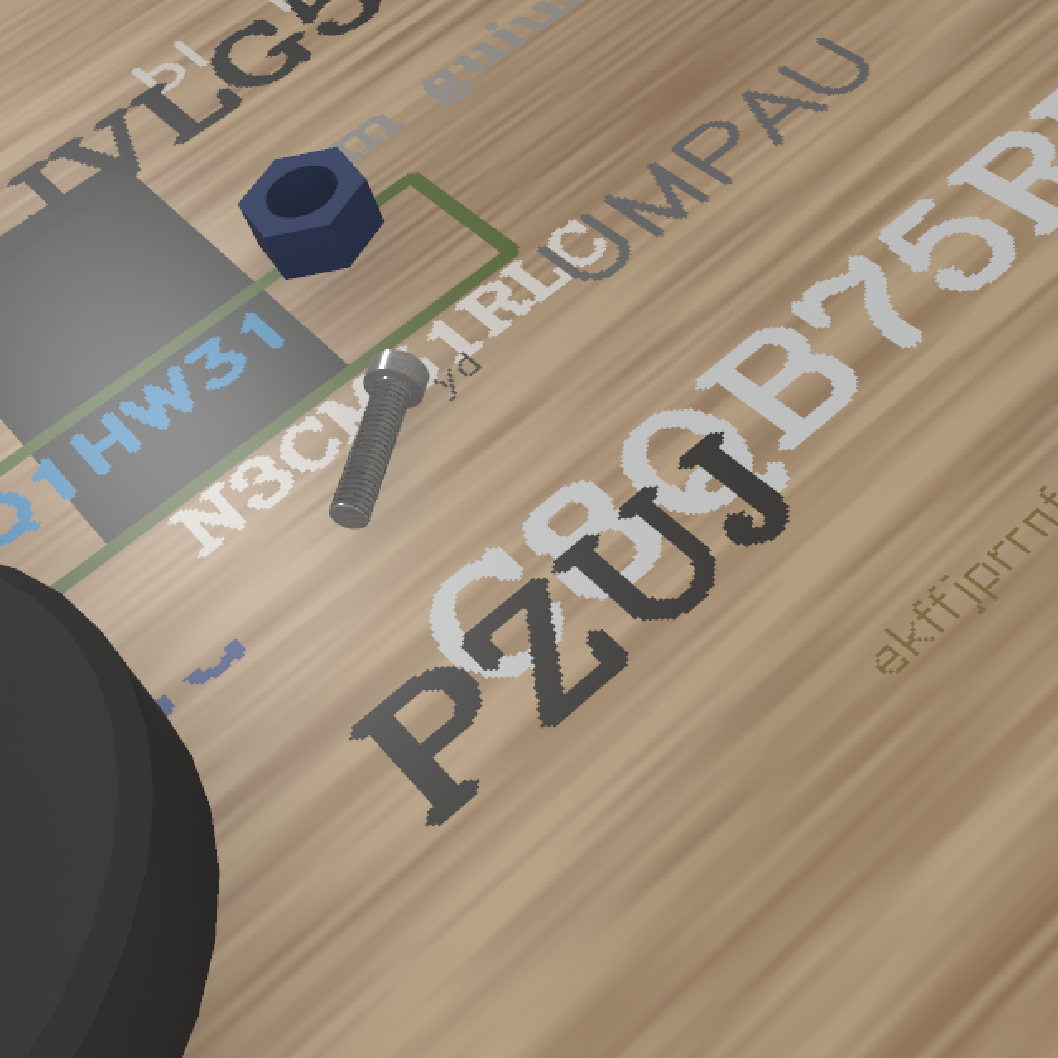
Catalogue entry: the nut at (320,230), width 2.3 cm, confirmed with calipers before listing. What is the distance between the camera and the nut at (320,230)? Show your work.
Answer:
Real size ≈ 2.3 cm (as stated)
Edge pixels: (256, 241), (367, 185)
Size in the image = √((367 - 256)² + (241 - 185)²) = 124 px
Focal length ≈ 1820 px
Depth = focal length × real size / size in the image = 1820 × 2.3 / 124 = 33.8 cm
